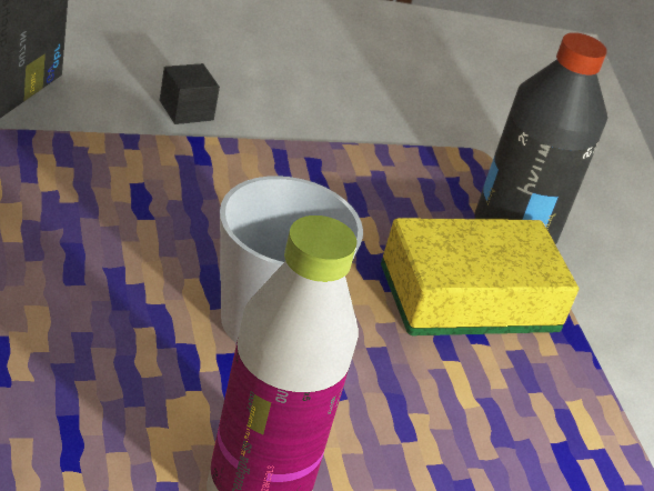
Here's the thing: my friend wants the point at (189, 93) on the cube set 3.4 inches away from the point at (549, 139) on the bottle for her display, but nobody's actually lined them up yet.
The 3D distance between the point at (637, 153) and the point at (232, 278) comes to 17.2 inches.
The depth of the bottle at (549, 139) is 31.1 inches.
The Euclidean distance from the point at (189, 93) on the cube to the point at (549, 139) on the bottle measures 10.2 inches.
